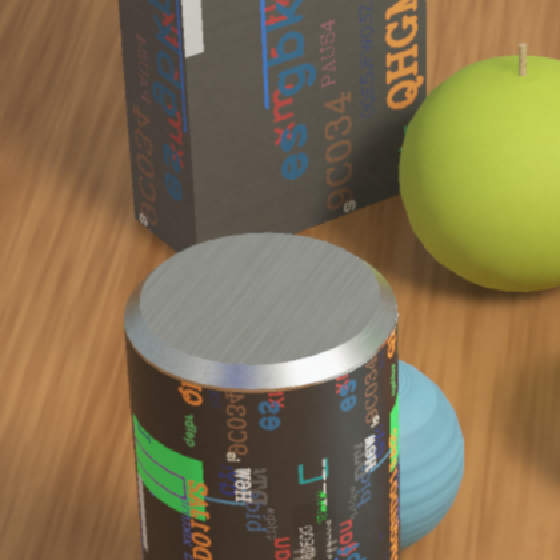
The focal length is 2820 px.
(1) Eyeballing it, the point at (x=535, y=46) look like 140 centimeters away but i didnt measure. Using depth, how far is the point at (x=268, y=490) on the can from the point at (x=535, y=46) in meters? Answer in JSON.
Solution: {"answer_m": 0.404}
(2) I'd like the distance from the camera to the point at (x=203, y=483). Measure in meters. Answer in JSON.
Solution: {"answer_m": 0.673}
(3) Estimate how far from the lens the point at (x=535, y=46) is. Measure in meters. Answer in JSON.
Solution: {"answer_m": 1.038}
